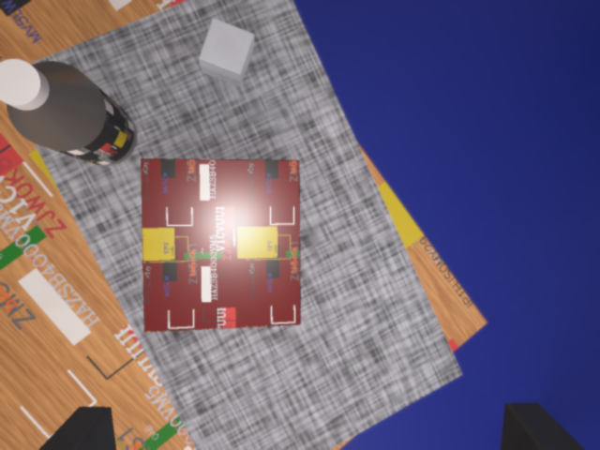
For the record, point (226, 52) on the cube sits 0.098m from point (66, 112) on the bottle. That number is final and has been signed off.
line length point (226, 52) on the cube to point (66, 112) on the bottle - 0.098m
